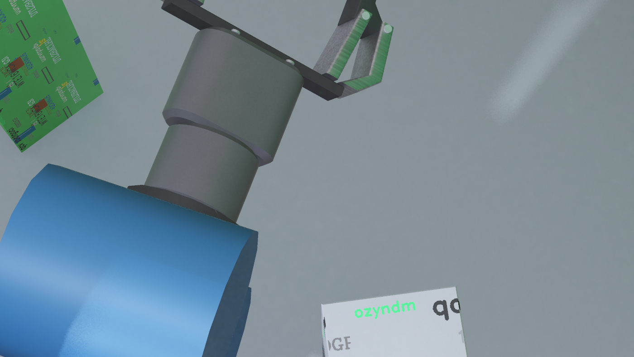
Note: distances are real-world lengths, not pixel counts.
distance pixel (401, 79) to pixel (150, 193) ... 32.1 cm
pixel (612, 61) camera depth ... 103.4 cm
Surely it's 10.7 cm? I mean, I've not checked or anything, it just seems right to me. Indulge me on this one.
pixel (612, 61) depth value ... 103.4 cm
